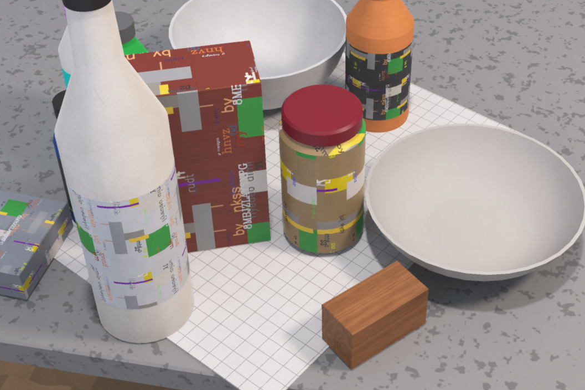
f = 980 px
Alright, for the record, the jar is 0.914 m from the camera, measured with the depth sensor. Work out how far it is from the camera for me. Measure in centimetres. 91.4 centimeters.
